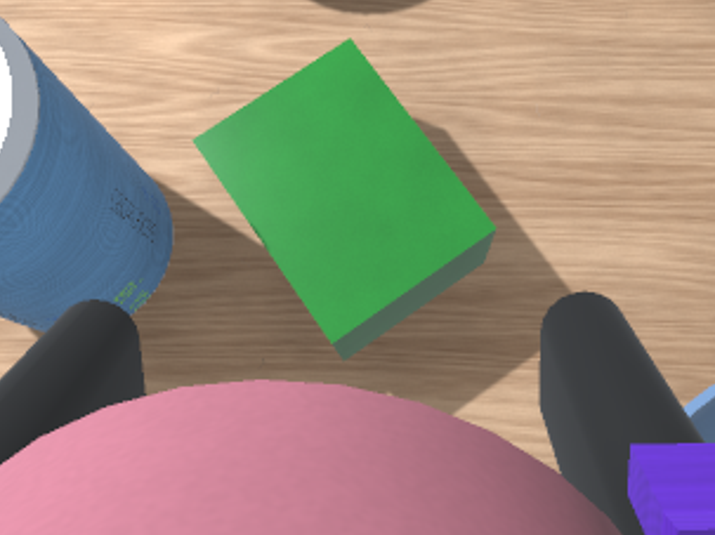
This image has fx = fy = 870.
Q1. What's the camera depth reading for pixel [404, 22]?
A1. 32.2 cm

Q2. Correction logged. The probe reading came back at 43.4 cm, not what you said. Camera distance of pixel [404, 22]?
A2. 43.4 cm

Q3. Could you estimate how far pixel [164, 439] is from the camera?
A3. 7.3 cm

